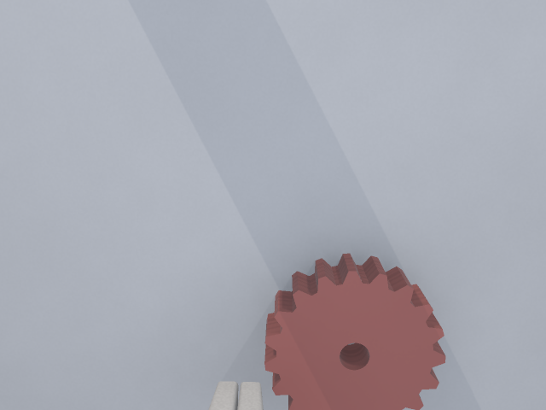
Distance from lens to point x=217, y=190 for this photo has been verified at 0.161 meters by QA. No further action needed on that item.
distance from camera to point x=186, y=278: 0.168 meters
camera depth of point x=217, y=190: 0.161 meters
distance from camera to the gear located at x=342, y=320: 0.154 meters
